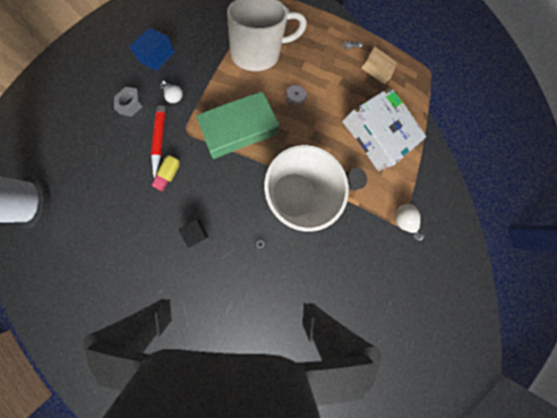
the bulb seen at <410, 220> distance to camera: 31 cm
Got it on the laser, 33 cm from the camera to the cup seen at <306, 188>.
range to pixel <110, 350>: 7 cm
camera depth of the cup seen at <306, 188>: 33 cm
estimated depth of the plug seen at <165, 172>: 29 cm
